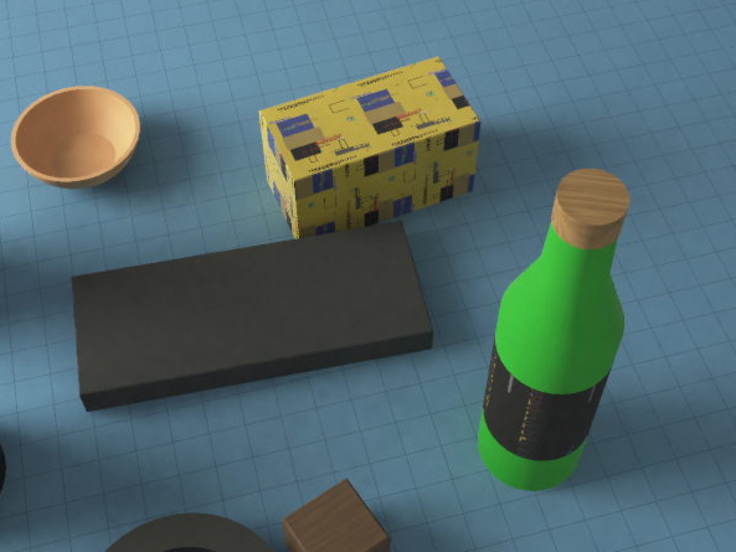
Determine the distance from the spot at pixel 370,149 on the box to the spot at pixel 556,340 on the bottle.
22.2 cm.
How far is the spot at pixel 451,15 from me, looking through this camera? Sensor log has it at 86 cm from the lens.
86 cm.
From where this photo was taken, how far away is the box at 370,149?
69 cm.
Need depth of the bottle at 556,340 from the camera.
51.4 cm.
